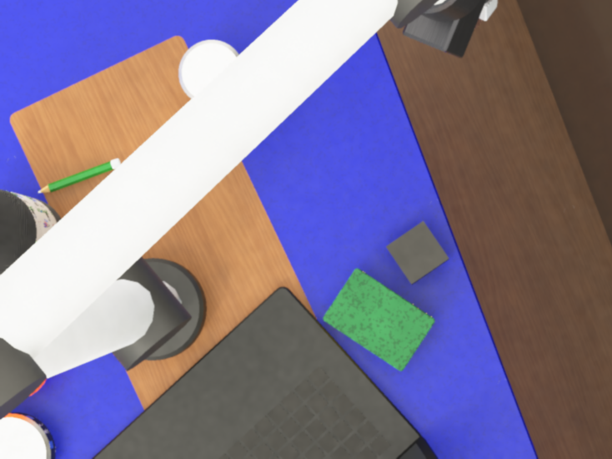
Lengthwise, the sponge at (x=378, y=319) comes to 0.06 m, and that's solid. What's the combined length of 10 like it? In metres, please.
0.6 m
